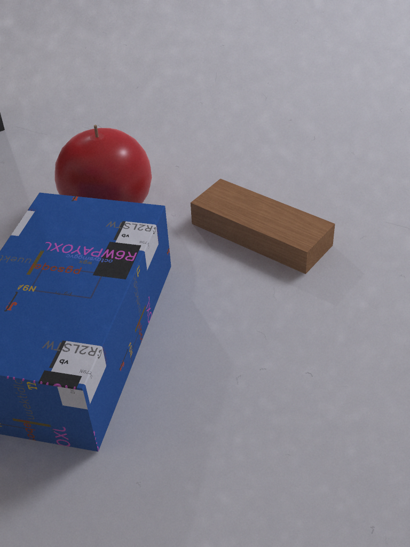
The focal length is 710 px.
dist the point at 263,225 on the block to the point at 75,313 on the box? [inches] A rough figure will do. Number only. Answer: 7
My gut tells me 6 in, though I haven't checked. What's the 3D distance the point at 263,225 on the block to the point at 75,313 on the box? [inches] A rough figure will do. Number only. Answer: 7
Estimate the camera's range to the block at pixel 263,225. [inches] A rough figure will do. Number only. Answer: 22
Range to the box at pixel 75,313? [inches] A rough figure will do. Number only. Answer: 17
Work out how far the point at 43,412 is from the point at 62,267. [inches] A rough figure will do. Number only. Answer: 4
